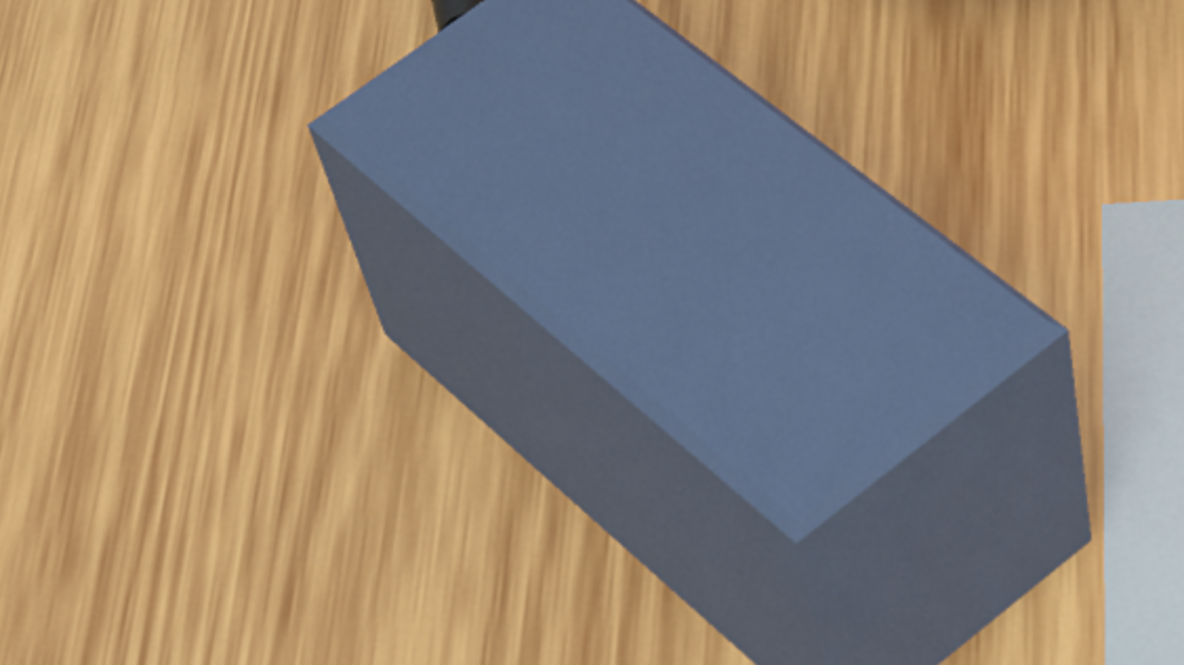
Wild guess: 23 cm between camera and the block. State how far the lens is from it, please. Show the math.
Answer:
True size ≈ 7.4 cm
Edge pixels: (412, 52), (1021, 595)
Size in pixels = √((1021 − 412)² + (595 − 52)²) = 816 px
Focal length ≈ 3370 px
Depth = focal length × true size ÷ size in pixels = 3370 × 7.4 ÷ 816 = 30.6 cm
